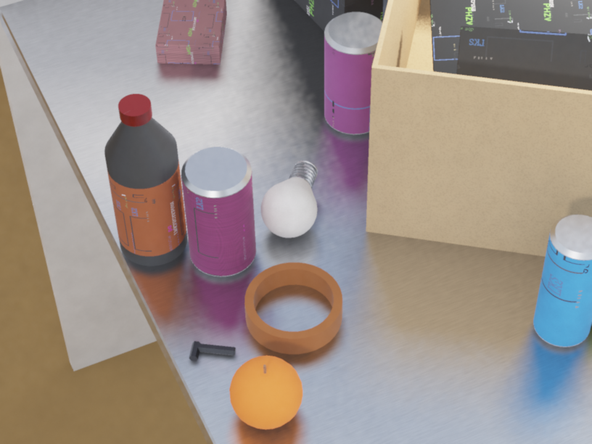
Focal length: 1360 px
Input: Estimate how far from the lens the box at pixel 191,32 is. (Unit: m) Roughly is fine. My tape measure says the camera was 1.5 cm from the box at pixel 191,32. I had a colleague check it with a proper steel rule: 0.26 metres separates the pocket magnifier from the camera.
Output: 1.5 cm can't be right. It looks like about 1.5 metres.
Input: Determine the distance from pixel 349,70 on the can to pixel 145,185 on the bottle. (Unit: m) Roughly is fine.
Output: The distance is about 0.3 metres.
